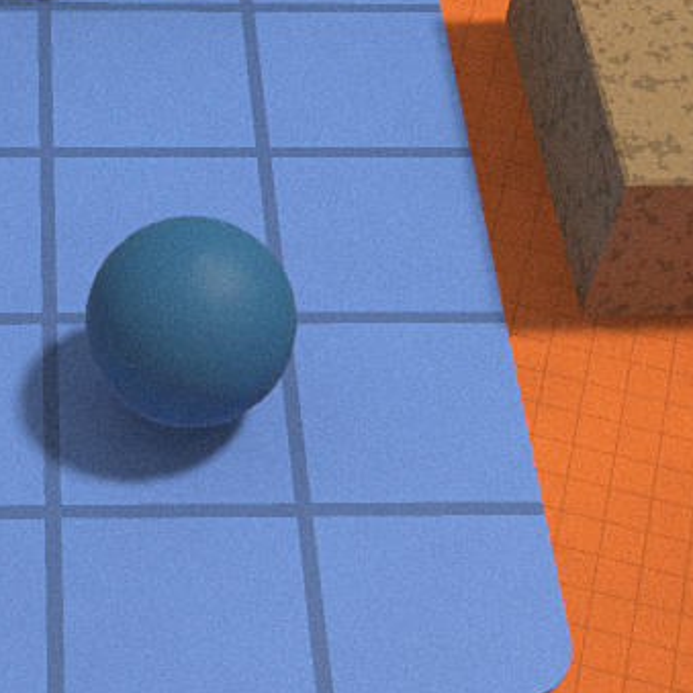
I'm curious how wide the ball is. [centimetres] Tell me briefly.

Something like 3.9 cm.

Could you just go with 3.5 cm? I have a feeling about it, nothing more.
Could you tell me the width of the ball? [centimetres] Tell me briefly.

roughly 3.9 cm

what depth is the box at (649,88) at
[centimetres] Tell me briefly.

Roughly 38.8 cm.

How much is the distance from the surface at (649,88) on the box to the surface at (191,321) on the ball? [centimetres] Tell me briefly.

Close to 10.9 cm.

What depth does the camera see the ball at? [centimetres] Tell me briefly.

Roughly 35.1 cm from the viewpoint.

